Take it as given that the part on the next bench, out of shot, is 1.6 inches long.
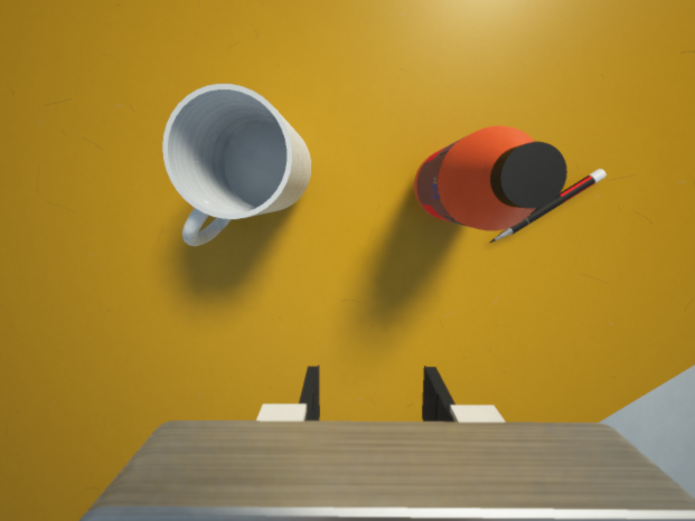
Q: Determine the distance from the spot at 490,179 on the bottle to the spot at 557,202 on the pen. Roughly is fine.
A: Estimated: 7 inches.
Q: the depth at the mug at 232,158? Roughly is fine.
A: Around 12 inches.
